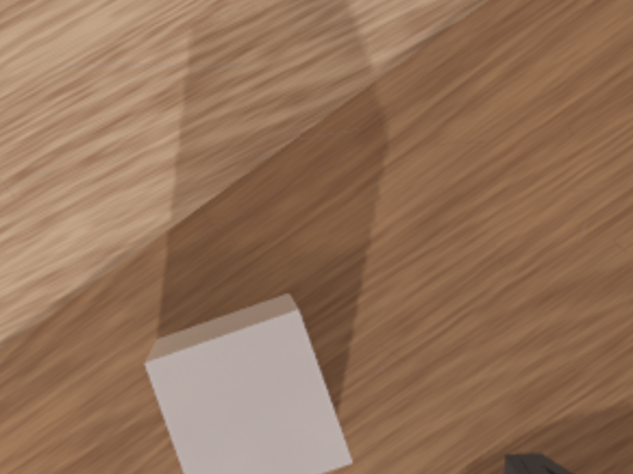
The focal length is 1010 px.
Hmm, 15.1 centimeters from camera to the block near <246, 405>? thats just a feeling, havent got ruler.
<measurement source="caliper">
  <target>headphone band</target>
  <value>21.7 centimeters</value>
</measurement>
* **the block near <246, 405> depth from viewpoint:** 24.4 centimeters
